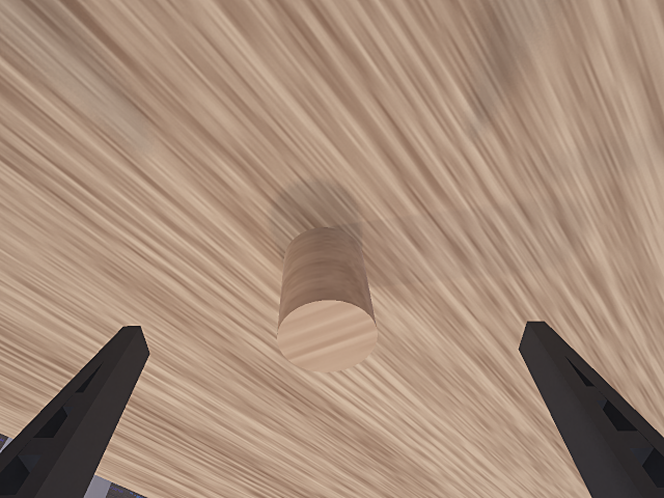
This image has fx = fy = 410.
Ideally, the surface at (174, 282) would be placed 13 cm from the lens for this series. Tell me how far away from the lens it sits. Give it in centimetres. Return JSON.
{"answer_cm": 18.1}
